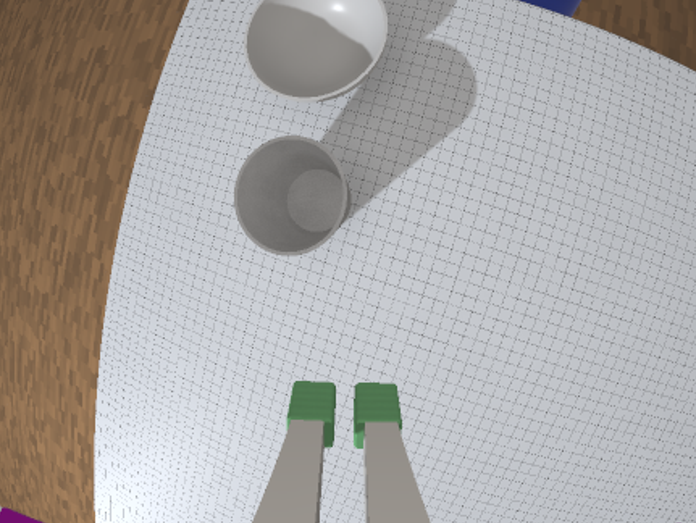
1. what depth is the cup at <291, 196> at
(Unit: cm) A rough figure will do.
39
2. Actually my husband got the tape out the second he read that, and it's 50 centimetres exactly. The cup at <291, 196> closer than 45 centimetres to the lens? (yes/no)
no
